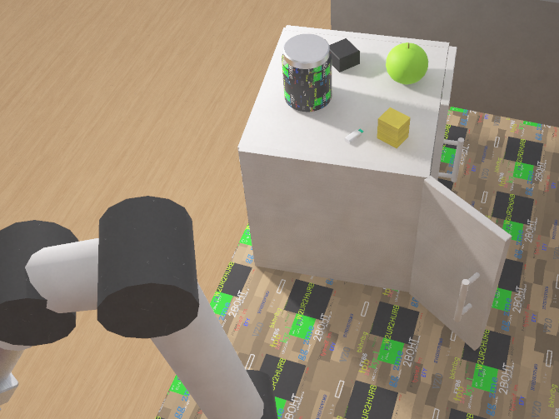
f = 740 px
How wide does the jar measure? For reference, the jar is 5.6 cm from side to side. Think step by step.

Physical span ≈ 5.6 cm (your figure)
So the width is 5.6 cm.
